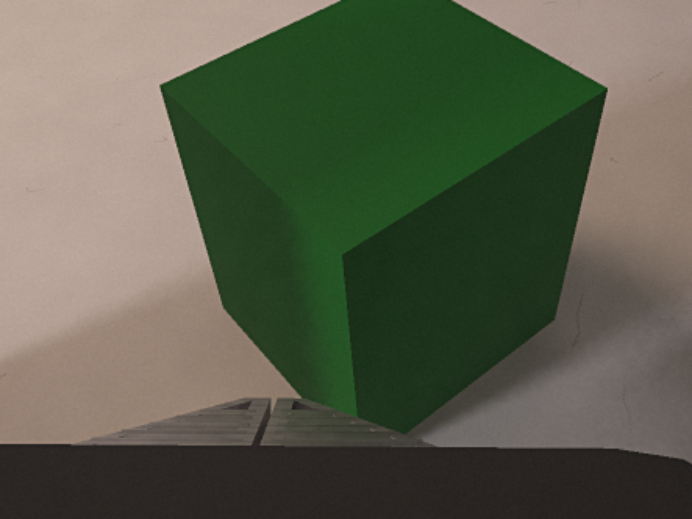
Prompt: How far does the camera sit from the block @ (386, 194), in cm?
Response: about 11.8cm

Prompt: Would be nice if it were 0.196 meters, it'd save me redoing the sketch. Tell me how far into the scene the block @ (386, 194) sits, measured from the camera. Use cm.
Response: about 11.8cm

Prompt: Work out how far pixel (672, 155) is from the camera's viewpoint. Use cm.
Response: about 21.4cm

